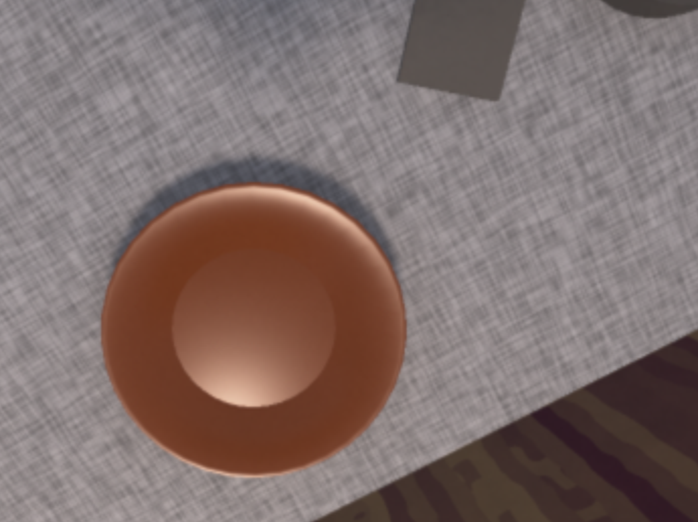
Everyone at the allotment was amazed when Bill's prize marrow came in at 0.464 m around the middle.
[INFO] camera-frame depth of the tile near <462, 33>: 0.322 m
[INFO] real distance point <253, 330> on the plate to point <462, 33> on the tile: 0.184 m
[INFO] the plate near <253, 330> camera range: 0.327 m
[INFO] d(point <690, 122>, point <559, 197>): 0.076 m
